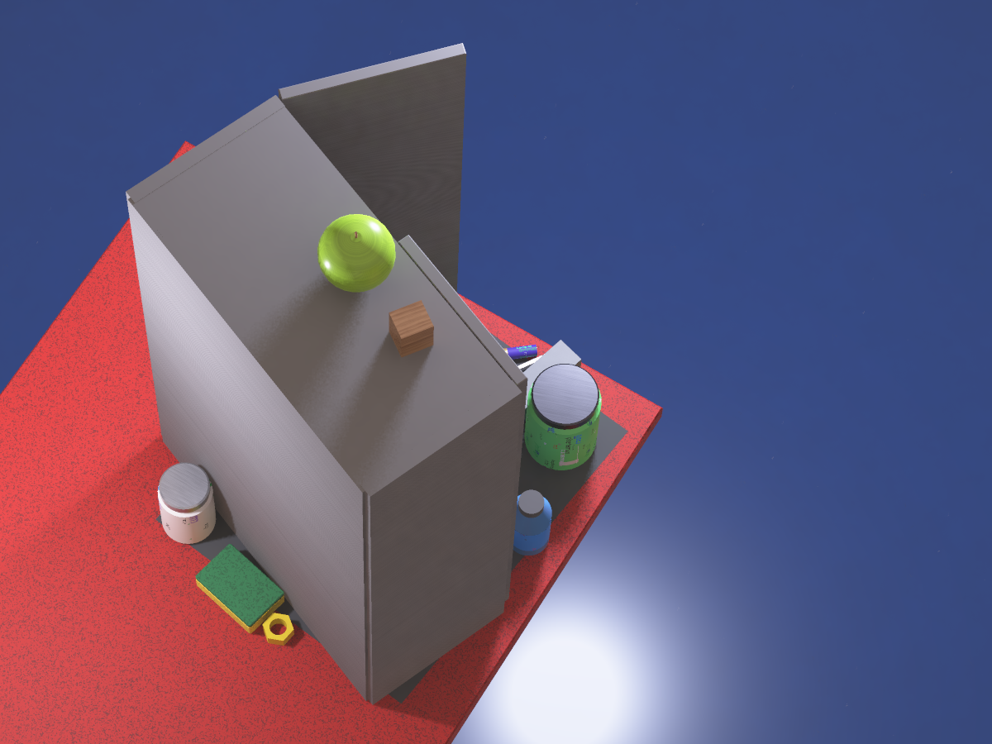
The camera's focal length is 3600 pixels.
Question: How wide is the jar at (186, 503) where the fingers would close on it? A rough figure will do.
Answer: 6 cm

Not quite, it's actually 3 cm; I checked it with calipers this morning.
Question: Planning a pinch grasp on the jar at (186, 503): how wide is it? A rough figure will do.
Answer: 3 cm

